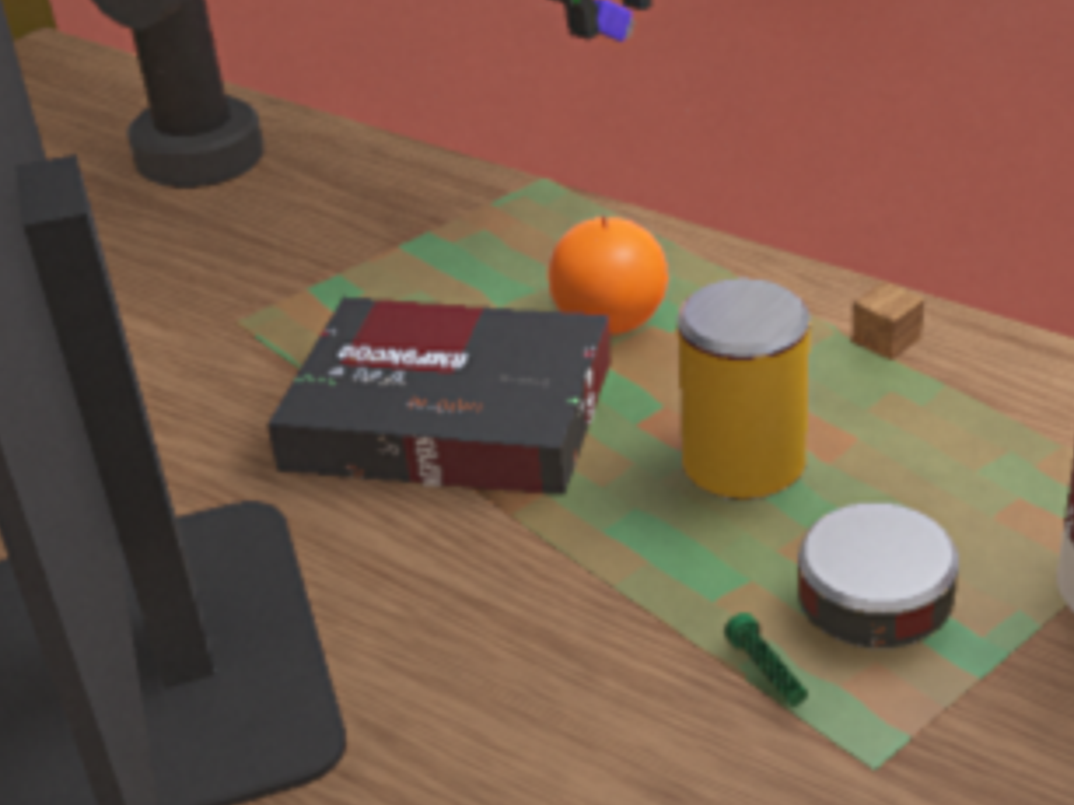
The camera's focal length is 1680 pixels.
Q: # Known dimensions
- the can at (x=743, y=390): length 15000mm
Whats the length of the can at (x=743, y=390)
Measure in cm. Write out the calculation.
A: 15000mm can't be right, so I'll go by the picture.
Depth ≈ 95.7 cm
Edges: (743, 281), (743, 498)
Apparent size = 498 - 281 = 217 px
Real size = depth * apparent size / focal length = 95.7 * 217 / 1680 = 12.4 cm
